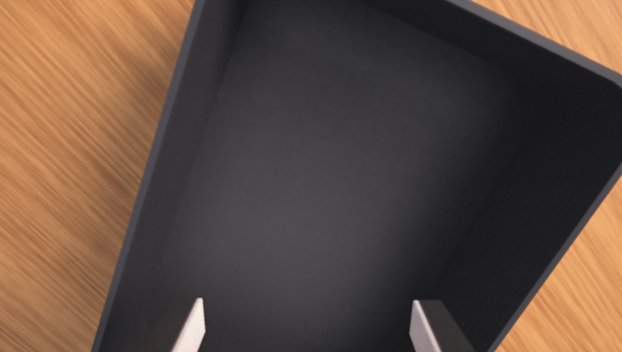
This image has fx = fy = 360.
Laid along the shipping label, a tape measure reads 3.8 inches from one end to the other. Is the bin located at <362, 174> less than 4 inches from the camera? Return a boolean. False
